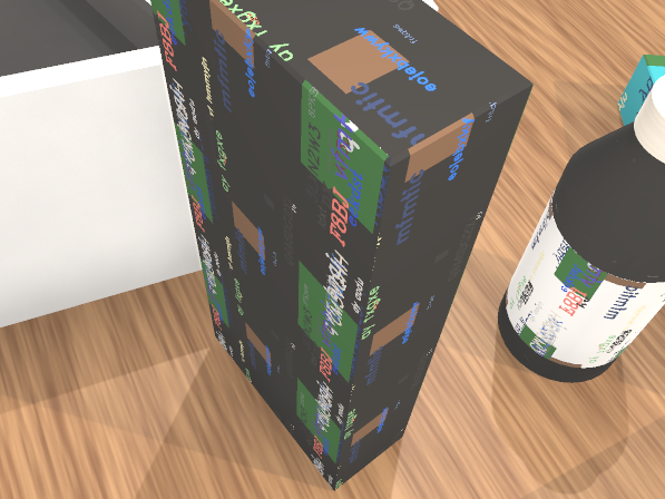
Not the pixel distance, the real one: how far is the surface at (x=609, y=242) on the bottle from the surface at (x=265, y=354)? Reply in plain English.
roughly 4.8 in
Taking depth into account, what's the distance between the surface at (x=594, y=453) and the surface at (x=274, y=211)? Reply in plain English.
7.4 in or so.
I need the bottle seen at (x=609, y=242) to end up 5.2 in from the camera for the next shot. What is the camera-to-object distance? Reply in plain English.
Its depth is about 8.7 in.
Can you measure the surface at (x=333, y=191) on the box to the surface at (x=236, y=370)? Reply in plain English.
The distance is about 6.8 in.
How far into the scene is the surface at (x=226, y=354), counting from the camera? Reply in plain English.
About 11.6 in from the camera.
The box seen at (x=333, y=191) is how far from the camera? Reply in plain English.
5.3 in.
